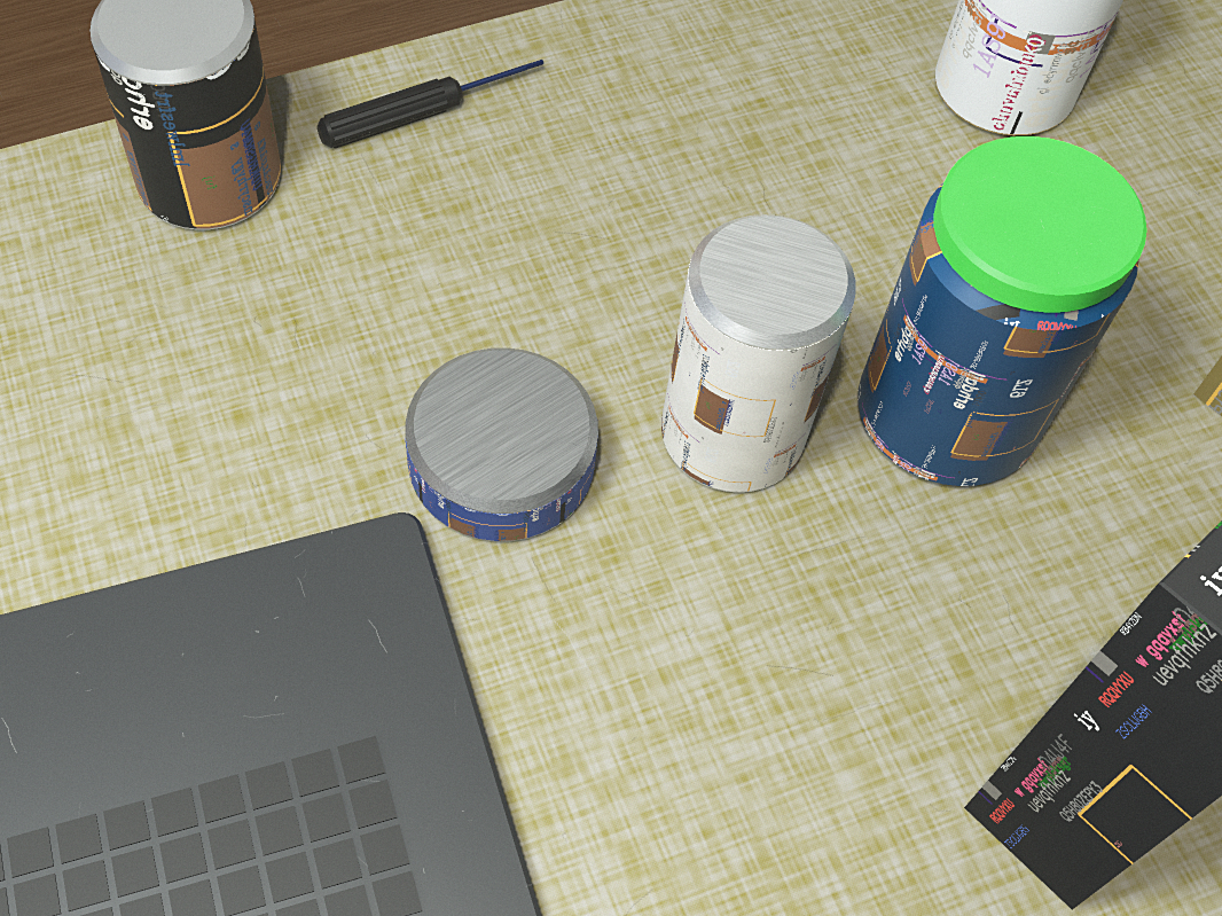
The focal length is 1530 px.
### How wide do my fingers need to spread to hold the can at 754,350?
6.3 cm

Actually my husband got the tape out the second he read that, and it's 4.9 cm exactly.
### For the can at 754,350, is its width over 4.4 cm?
yes

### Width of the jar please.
6.4 cm

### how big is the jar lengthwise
12.4 cm

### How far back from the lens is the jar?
45.4 cm

